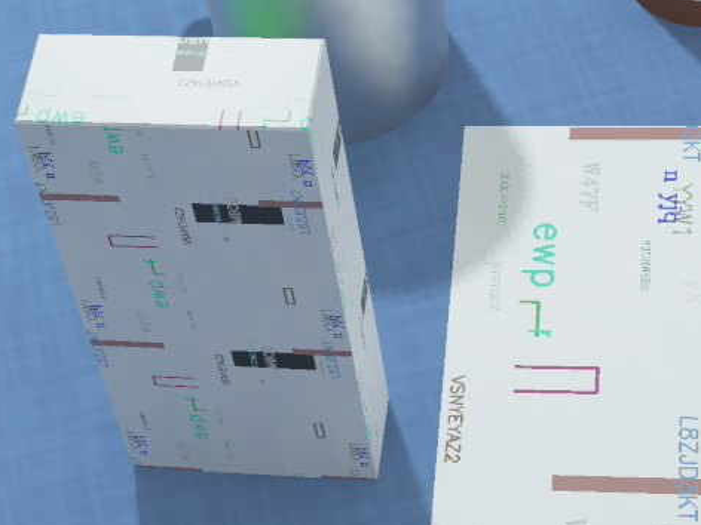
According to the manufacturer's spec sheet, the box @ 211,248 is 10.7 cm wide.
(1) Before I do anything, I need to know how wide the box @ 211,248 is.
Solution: 10.7 cm
